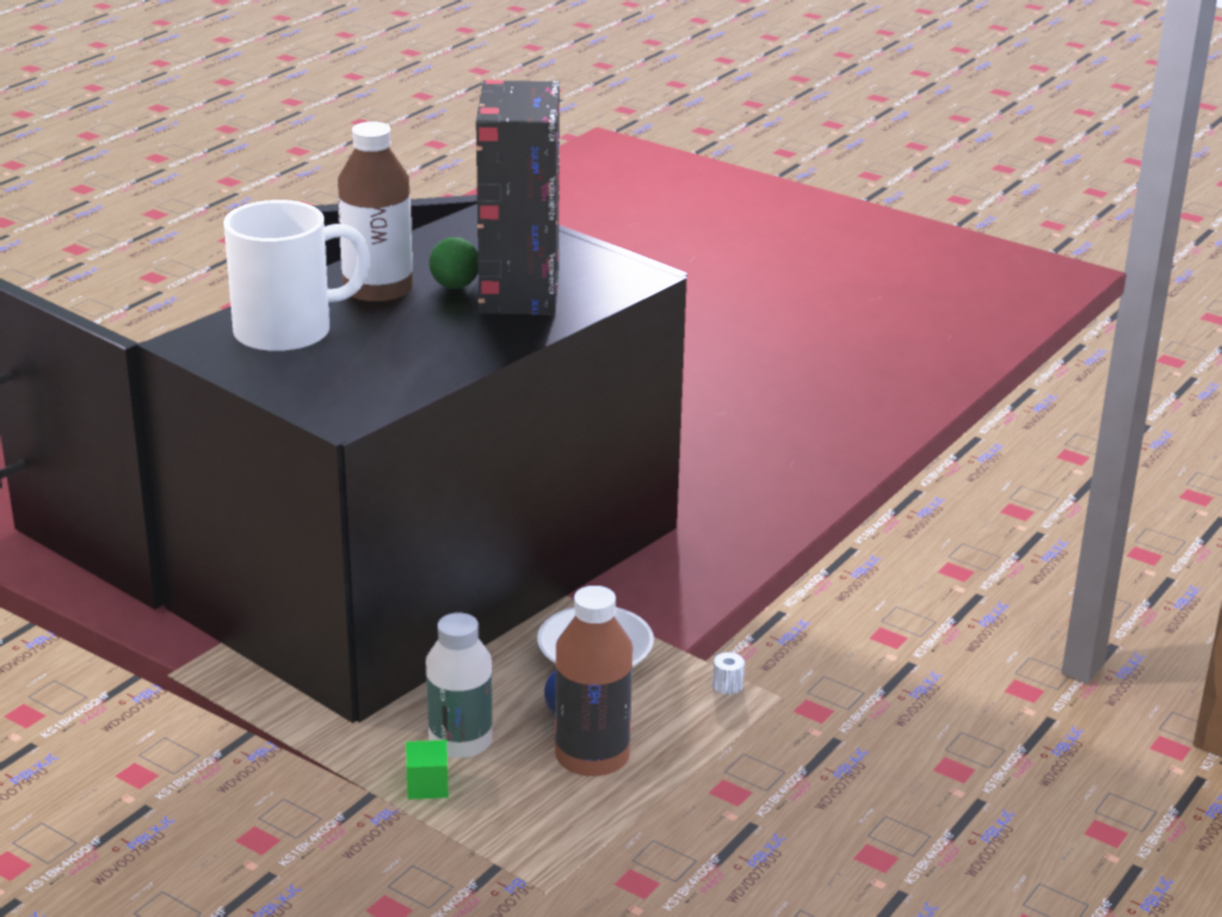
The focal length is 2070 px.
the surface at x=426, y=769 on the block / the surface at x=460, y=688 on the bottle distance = 0.07 meters.
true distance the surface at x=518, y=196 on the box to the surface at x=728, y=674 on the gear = 0.42 meters.
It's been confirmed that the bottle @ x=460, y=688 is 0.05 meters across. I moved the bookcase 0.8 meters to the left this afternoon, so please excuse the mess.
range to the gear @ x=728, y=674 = 1.74 meters.
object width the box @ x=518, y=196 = 0.07 meters.
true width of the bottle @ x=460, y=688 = 0.05 meters.
